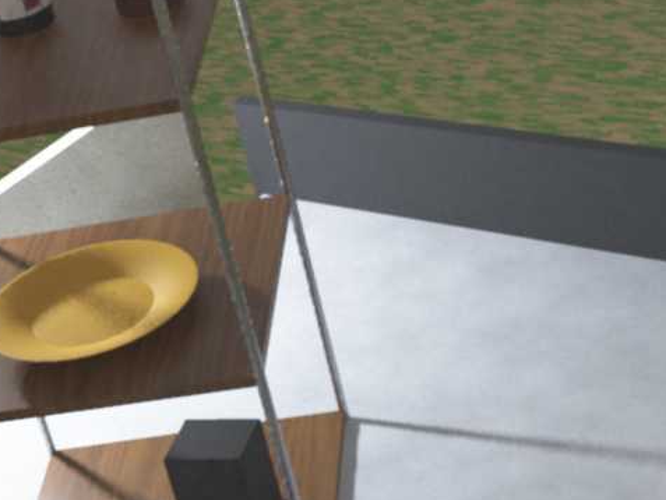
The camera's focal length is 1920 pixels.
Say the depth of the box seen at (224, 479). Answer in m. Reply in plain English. The range from the camera to the box seen at (224, 479) is 1.61 meters.
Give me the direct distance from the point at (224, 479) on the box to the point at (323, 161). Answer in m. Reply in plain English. As the crow flies, the point at (224, 479) on the box to the point at (323, 161) is 0.6 meters.
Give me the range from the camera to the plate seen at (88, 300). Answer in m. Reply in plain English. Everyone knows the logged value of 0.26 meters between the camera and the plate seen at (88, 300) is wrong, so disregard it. The z-distance from the camera to the plate seen at (88, 300) is 1.57 meters.
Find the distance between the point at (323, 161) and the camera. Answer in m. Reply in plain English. Measured from the camera, the point at (323, 161) is 2.13 meters away.
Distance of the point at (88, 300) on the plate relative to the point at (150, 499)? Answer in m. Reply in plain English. A straight line from the point at (88, 300) on the plate to the point at (150, 499) would be 0.24 meters long.
